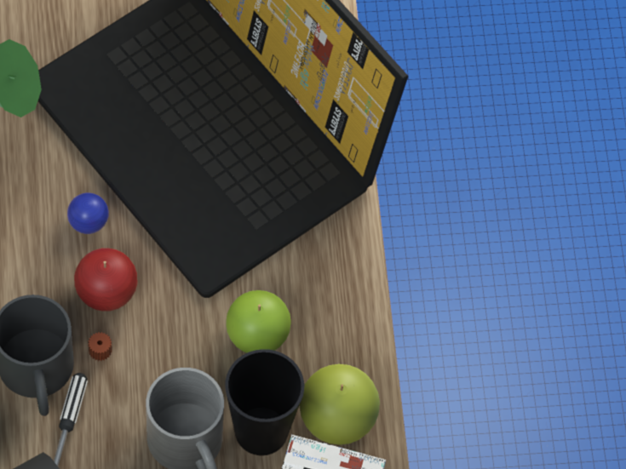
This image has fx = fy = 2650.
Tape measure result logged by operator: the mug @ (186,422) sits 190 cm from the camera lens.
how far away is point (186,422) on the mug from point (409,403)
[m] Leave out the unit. 0.6
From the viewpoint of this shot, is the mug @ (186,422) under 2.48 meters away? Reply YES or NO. YES.
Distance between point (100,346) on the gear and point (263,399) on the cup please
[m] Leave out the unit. 0.12
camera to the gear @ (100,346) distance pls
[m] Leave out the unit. 1.91
